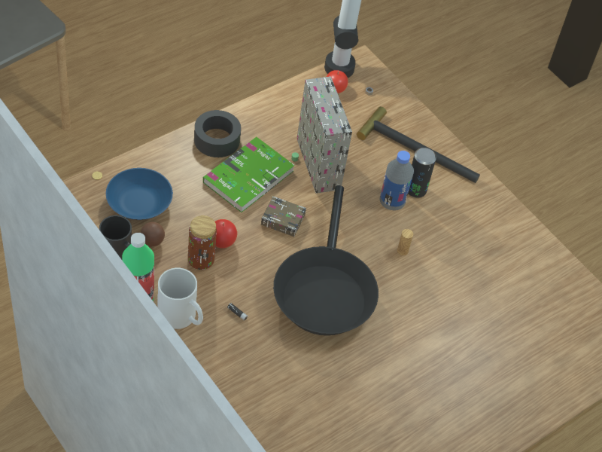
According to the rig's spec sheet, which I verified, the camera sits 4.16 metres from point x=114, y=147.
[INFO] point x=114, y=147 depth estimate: 4.16 metres
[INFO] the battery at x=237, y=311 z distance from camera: 2.77 metres
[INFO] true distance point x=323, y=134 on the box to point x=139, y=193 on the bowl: 0.47 metres
